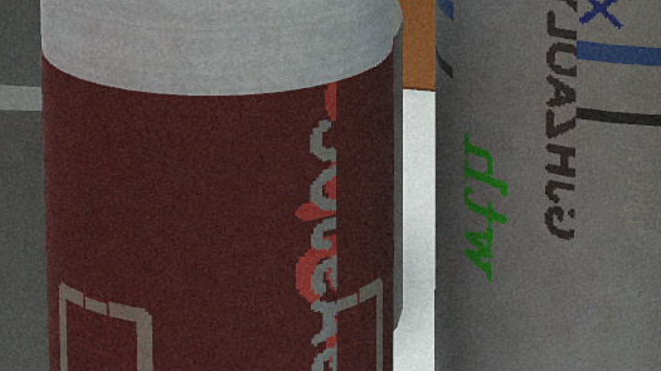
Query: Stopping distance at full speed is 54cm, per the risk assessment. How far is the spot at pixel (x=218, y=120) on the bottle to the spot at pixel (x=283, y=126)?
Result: Straight line: 0.8cm.
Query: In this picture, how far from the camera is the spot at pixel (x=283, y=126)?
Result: The spot at pixel (x=283, y=126) sits about 55.9cm away.
